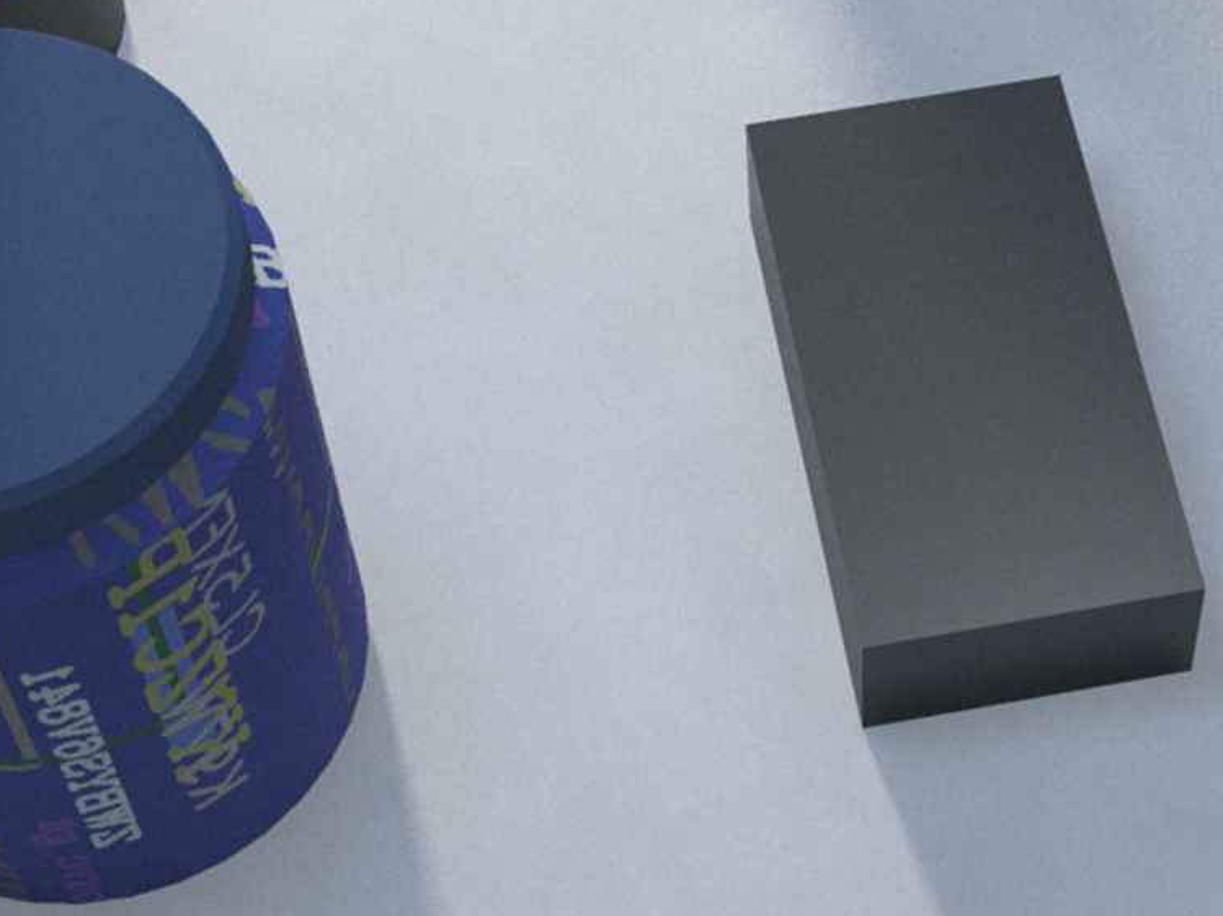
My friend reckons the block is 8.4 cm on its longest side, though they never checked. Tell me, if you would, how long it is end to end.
About 10.8 cm.
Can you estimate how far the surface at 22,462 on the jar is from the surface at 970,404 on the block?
About 17.2 cm.
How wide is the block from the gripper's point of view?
About 5.8 cm.
